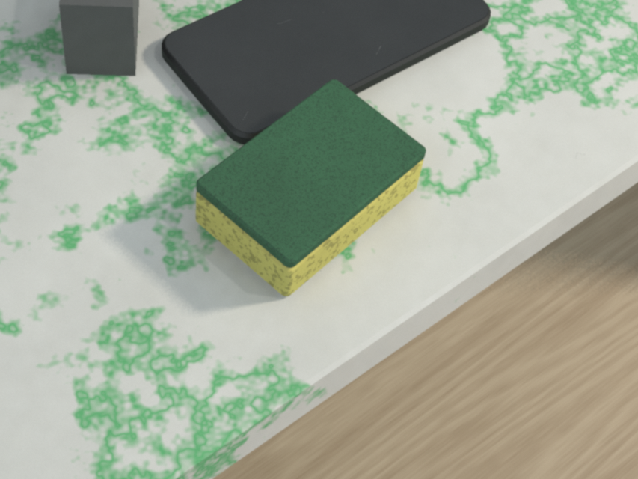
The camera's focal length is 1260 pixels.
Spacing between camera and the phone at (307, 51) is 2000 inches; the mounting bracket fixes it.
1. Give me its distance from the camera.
2000 inches can't be right. It looks like about 24.3 inches.
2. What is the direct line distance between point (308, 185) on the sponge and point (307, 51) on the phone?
Roughly 4 inches
